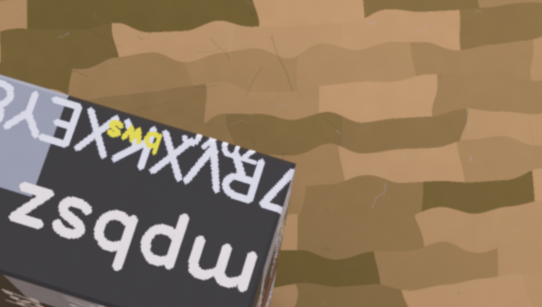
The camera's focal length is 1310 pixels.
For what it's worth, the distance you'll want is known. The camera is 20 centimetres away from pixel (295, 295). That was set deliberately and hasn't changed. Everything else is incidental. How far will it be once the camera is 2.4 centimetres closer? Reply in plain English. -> It works out to 17.6 centimetres.
